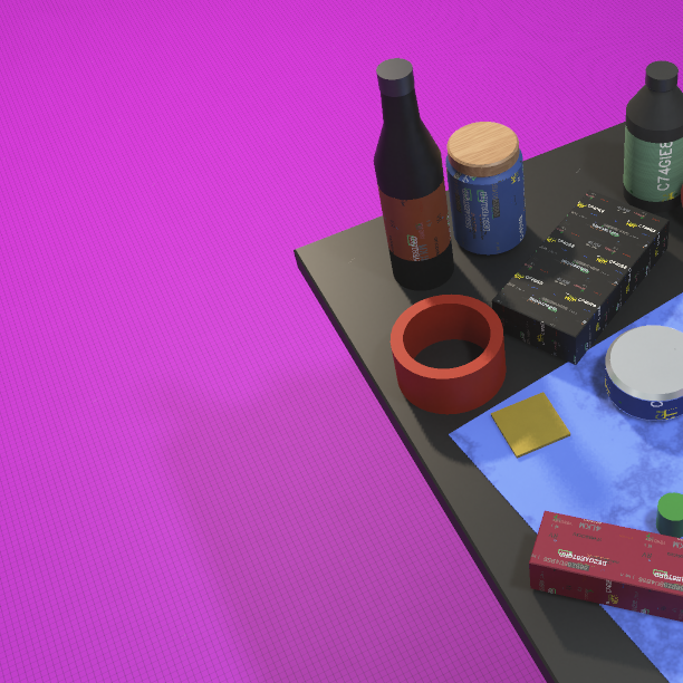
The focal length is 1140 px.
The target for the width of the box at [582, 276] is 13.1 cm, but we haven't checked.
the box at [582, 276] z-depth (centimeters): 103.3
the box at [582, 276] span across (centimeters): 9.5
